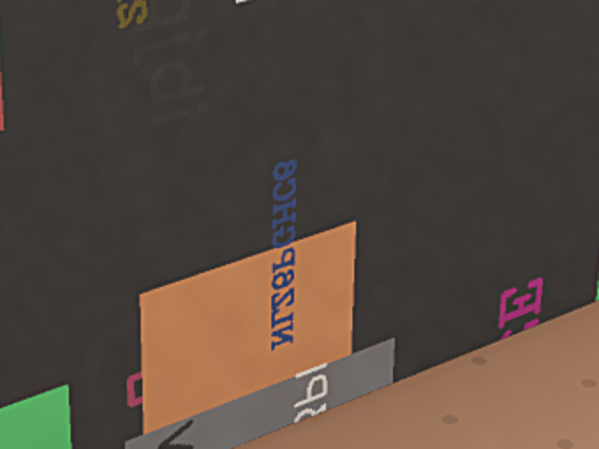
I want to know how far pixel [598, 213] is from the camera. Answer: 0.332 meters.
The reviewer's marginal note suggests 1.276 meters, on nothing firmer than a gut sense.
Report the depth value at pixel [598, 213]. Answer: 0.332 meters.
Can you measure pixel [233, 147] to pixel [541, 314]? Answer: 0.086 meters.
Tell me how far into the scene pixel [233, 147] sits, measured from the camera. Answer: 0.272 meters.
